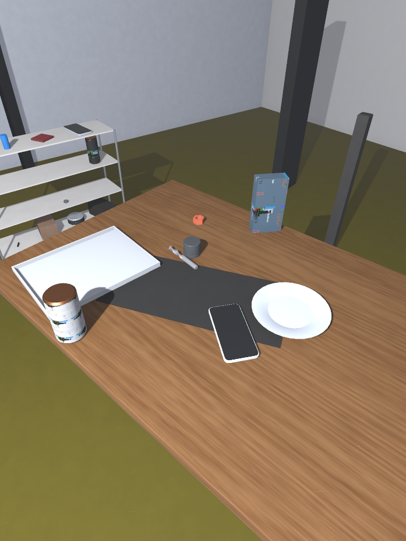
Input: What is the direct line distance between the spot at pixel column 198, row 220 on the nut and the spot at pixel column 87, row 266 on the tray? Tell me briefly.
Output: 37.3 cm
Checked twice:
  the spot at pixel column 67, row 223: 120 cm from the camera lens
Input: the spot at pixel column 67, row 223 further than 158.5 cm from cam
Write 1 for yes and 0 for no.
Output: 0
